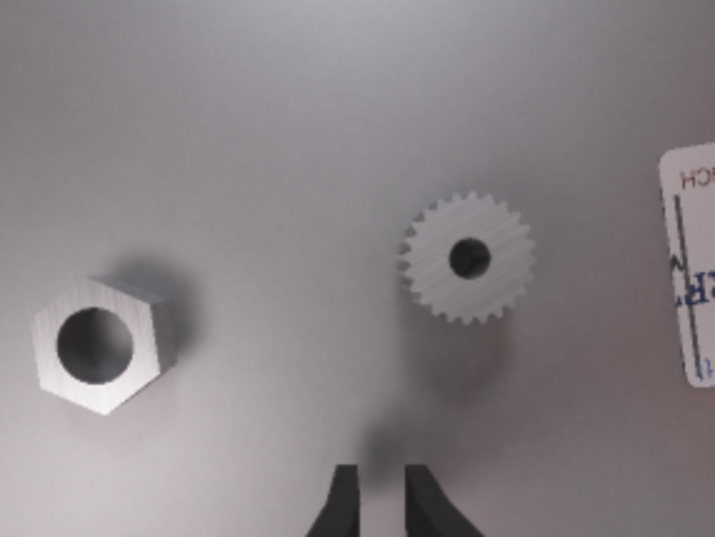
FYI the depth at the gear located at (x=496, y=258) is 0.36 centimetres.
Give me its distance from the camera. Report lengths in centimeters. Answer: That 0.36 centimetres doesn't fit this picture. I'd estimate 12.2 centimetres.
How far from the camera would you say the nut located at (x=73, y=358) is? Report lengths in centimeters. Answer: about 13.5 centimetres
